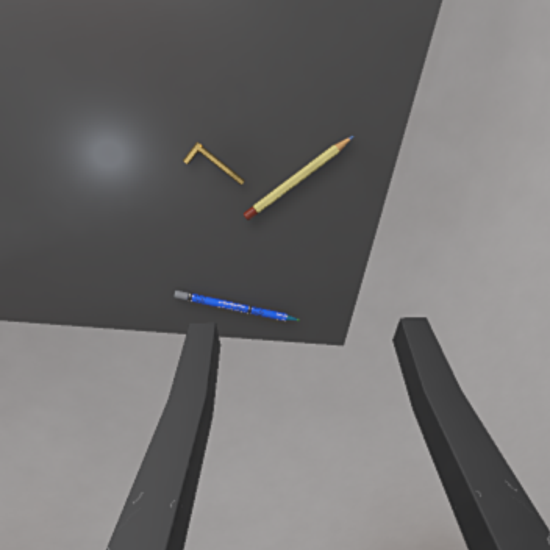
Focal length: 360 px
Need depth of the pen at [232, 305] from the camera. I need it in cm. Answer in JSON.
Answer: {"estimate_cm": 41.5}
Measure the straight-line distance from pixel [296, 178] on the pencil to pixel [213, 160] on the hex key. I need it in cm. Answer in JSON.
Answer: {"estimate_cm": 8.4}
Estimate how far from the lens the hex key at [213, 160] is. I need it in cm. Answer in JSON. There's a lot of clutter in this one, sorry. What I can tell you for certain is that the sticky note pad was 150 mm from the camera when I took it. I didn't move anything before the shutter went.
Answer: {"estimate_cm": 34.3}
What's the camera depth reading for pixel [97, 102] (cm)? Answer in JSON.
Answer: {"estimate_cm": 31.4}
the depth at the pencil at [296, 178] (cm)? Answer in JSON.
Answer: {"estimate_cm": 35.8}
